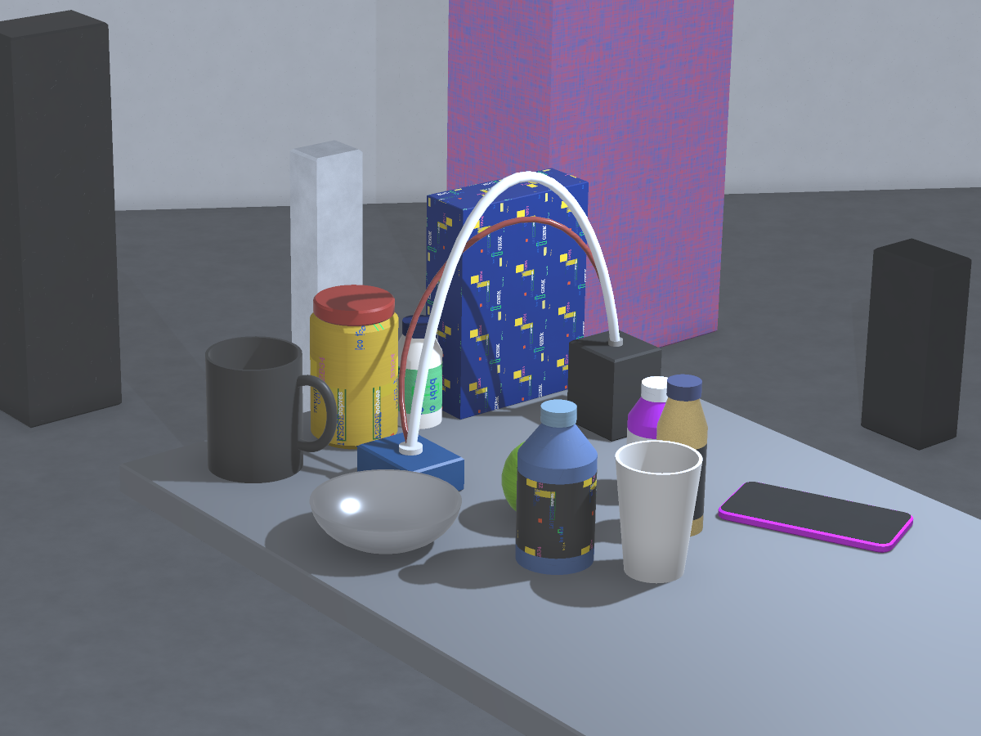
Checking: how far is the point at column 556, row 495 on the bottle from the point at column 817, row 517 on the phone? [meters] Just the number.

0.26

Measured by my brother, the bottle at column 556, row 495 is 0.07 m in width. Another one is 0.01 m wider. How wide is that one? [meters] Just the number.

0.08

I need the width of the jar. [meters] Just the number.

0.09

